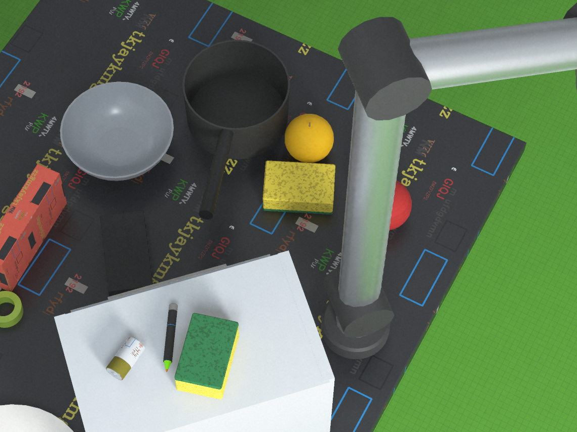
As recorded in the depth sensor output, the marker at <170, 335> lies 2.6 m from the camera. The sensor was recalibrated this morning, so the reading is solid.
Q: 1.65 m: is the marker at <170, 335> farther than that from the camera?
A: Yes.
